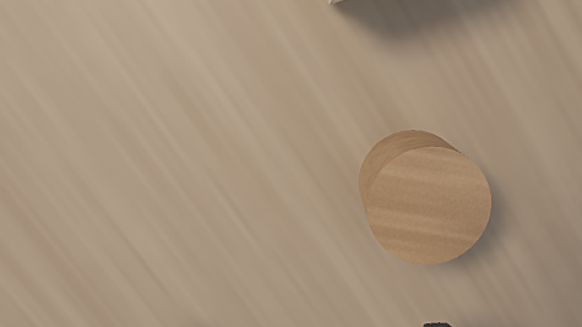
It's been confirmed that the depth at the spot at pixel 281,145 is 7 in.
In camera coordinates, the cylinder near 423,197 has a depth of 6 in.
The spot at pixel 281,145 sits 7 in from the camera.
